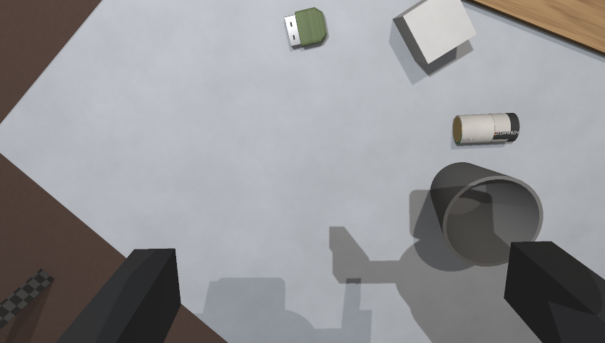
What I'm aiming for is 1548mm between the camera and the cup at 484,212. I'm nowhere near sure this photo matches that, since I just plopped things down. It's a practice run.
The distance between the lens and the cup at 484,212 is 394mm.
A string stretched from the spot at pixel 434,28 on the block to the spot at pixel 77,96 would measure 321mm.
